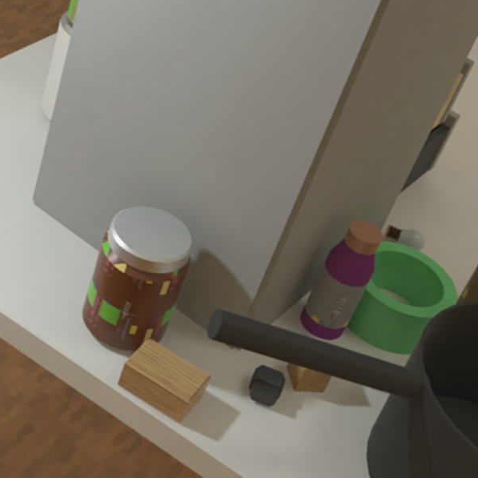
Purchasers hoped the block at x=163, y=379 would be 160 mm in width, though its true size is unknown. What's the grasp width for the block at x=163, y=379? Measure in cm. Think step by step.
Depth: about 84.8 cm
Opposite edges: (149, 403), (178, 356)
Span in the image = sqrt((178 - 149)^2 + (403 - 356)^2) = 55 px
Focal length: about 1080 px
True span = depth * span in the image / focal length = 84.8 * 55 / 1080 = 4.3 cm
